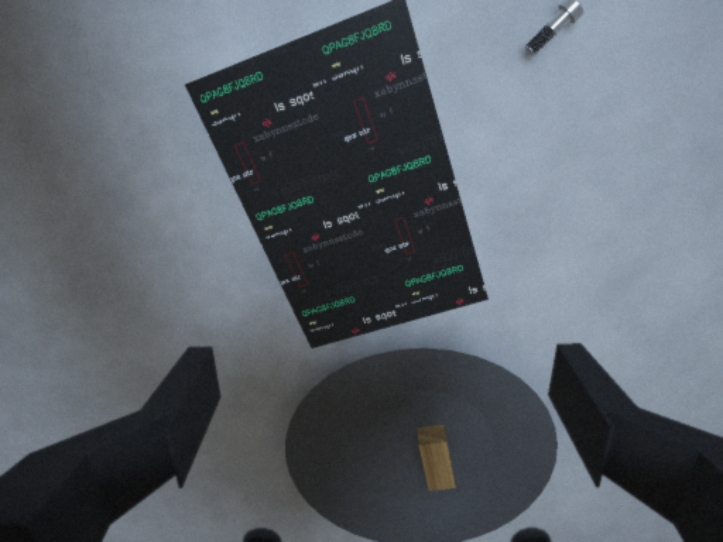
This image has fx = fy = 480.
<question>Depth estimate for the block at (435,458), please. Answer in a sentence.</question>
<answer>The camera is 36.8 cm from the block at (435,458).</answer>
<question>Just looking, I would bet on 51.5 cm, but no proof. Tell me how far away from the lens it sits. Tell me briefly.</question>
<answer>36.8 cm from the camera.</answer>
